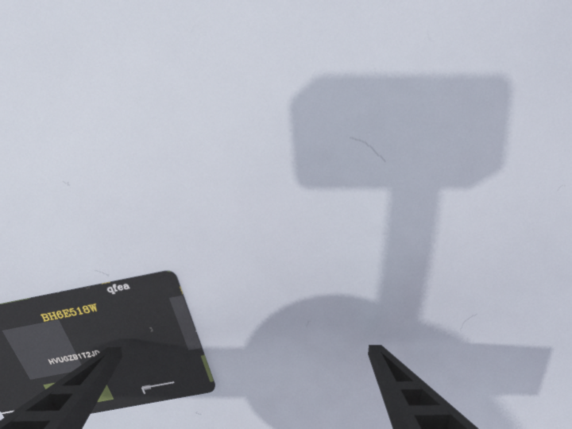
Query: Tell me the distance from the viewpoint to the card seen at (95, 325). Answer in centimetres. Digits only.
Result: 11.9
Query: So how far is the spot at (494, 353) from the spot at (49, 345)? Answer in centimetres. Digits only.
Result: 16.6
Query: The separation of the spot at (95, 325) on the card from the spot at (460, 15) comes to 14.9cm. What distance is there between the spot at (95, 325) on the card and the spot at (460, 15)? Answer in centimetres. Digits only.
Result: 14.9
